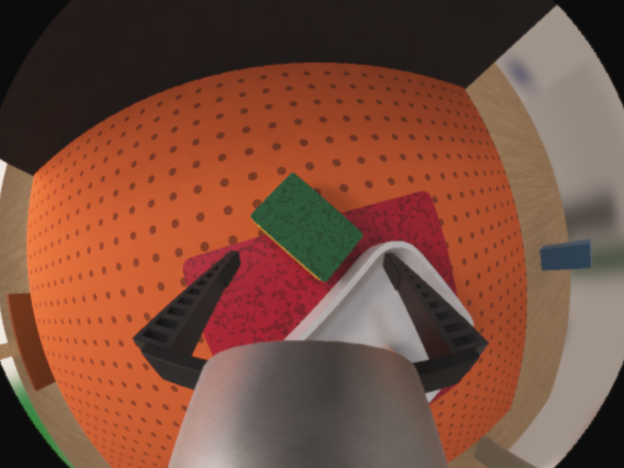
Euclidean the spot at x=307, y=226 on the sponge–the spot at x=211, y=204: 0.13 meters
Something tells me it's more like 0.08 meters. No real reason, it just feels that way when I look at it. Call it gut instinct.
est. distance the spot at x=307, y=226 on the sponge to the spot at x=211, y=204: 0.13 meters
